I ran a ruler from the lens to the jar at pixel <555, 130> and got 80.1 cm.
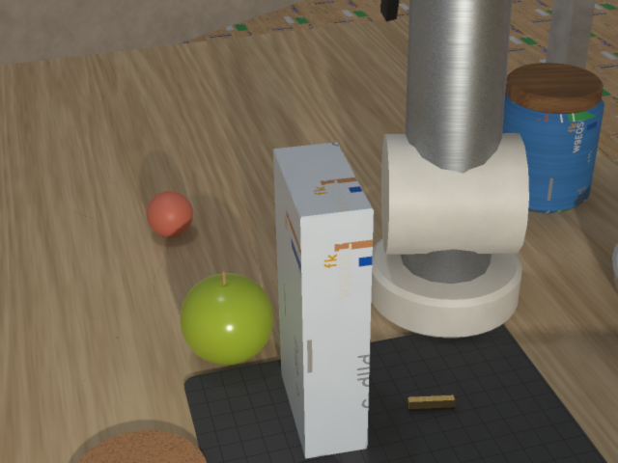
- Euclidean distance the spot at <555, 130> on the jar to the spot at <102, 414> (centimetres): 44
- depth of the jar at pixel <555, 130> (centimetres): 80.1
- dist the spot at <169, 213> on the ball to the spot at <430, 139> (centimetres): 25.7
